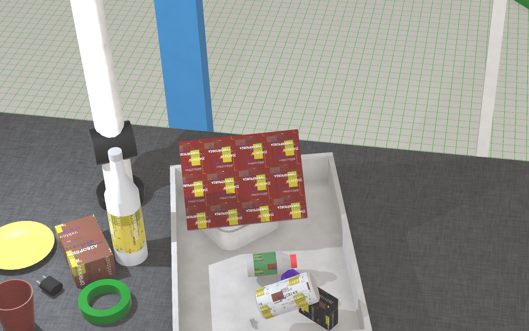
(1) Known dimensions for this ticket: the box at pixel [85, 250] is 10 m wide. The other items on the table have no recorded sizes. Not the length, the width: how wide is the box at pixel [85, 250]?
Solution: About 10 centimeters, going by the photo. Is 10 m a typo?
